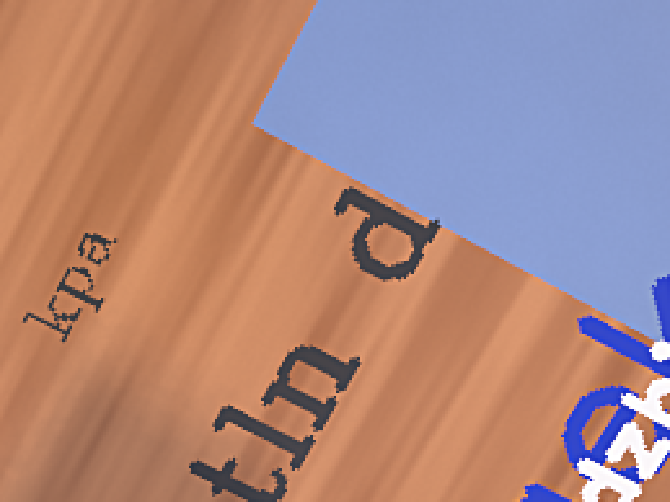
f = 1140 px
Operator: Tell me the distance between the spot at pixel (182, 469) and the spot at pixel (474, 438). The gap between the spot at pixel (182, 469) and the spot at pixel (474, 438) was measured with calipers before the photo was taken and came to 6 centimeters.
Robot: Straight line: 6 centimeters.
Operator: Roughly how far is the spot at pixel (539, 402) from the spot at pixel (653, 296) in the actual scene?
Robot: I get 3 centimeters.
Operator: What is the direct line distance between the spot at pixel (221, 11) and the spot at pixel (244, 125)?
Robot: Straight line: 2 centimeters.
